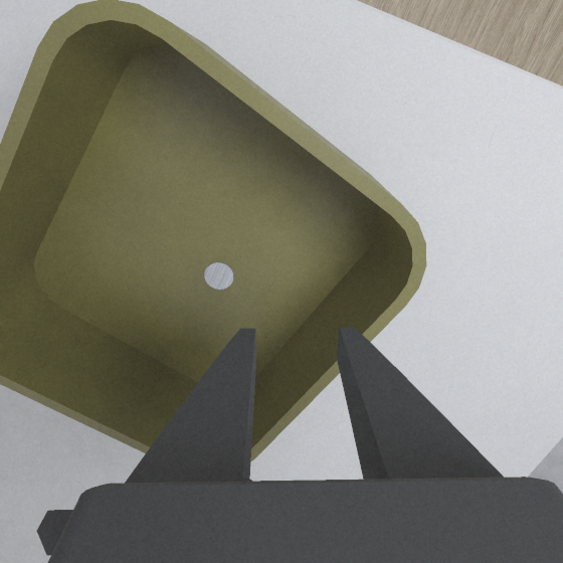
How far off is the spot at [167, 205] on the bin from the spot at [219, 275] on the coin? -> about 5.8 cm
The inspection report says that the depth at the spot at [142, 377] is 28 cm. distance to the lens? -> 28 cm
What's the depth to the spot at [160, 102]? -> about 22.4 cm
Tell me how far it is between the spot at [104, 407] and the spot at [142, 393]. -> about 3 cm
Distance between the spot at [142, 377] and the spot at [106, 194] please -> about 12.9 cm
